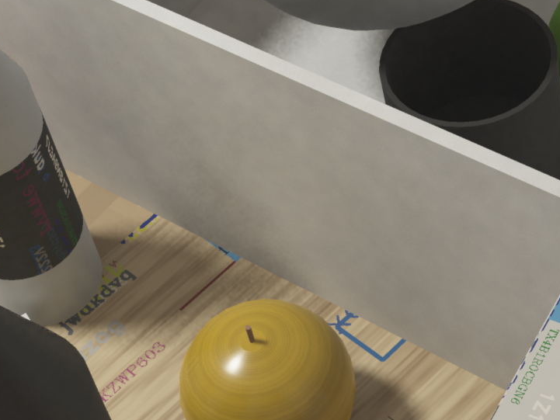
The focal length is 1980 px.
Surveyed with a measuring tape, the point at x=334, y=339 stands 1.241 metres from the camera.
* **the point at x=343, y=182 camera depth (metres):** 1.22
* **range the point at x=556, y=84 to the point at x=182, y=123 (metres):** 0.251
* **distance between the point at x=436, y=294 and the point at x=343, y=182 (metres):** 0.098
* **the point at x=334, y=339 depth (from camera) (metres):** 1.241
